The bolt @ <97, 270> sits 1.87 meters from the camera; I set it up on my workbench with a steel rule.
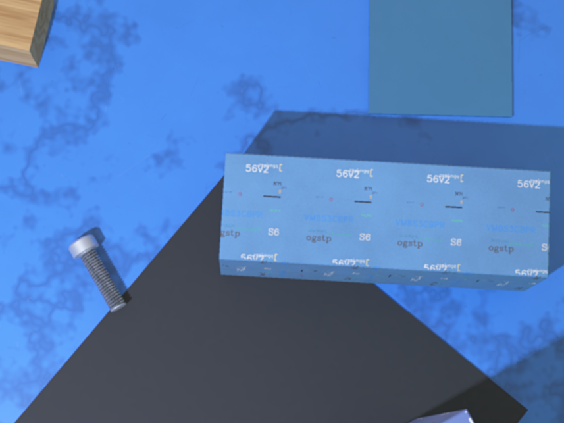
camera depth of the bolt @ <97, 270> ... 1.87 meters
